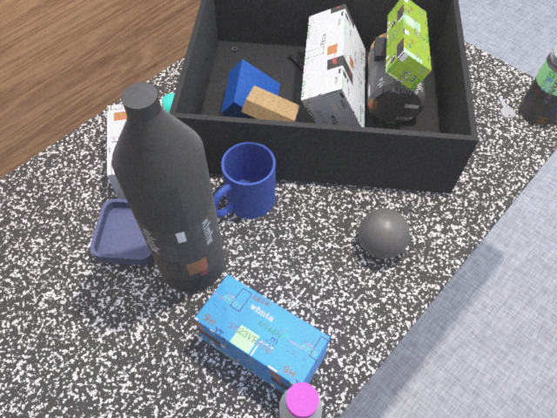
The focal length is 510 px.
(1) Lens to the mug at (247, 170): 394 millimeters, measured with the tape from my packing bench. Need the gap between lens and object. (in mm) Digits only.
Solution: 394
